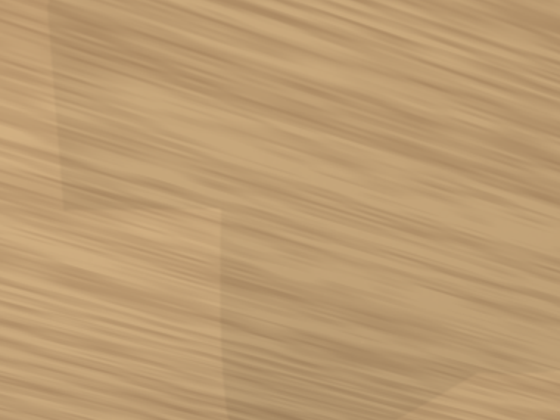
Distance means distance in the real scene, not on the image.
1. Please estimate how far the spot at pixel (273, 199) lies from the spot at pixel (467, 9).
Close to 0.033 metres.
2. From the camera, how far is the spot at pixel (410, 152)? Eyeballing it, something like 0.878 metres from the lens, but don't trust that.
Estimated at 0.109 metres.
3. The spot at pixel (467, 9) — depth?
The depth is 0.102 metres.
